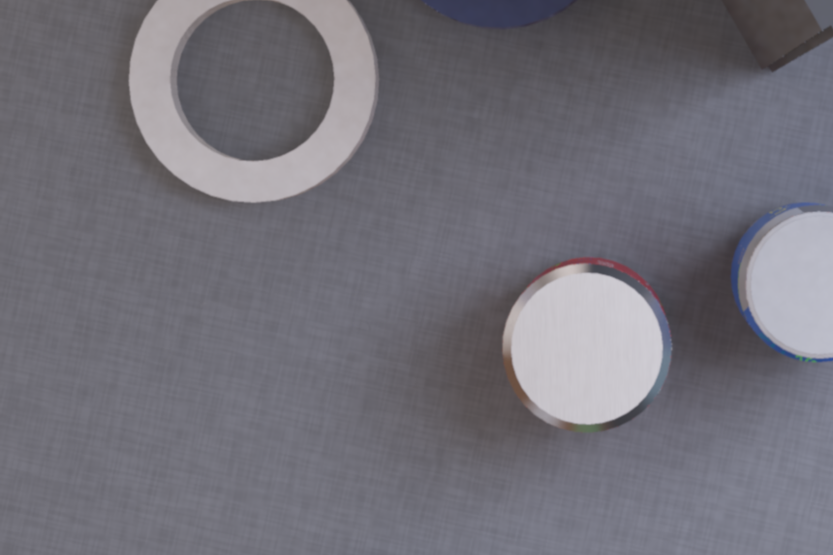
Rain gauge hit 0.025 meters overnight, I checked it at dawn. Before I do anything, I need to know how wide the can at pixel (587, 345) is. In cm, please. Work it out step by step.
Distance from the camera ~ 149.6 cm
Edge pixels: (526, 406), (648, 284)
Apparent span = sqrt((648 - 526)**2 + (406 - 284)**2) = 173 px
Focal length ~ 3420 px
Real span = distance from the camera * apparent span / focal length = 149.6 * 173 / 3420 = 7.6 cm
